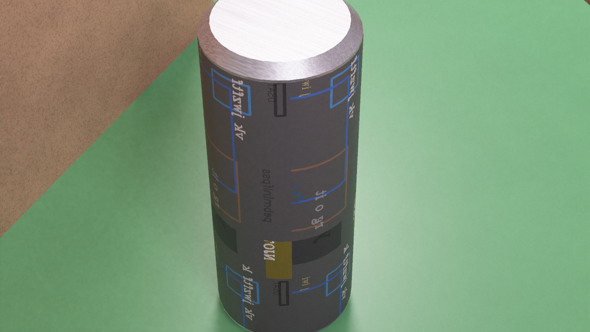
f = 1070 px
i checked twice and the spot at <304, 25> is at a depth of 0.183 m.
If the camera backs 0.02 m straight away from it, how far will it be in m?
It works out to 0.203 m.
